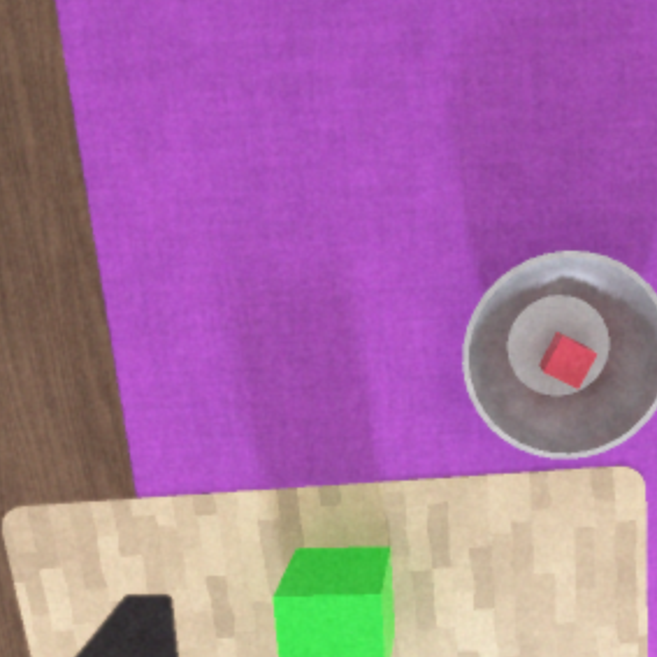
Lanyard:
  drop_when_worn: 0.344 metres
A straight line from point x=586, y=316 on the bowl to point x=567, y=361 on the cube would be 0.031 metres long.
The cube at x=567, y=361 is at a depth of 0.355 metres.
